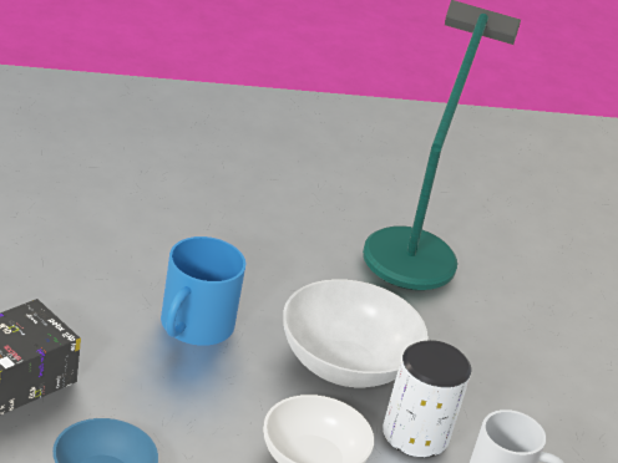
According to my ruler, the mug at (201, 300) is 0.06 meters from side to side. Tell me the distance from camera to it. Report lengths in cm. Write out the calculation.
Real span = 6.0 cm (given)
Endpoints: (166, 285), (240, 296)
Apparent span = √((240 - 166)² + (296 - 285)²) = 75 px
Focal length ≈ 1510 px
Depth = focal length · real span / apparent span = 1510 · 6.0 / 75 = 120.8 cm
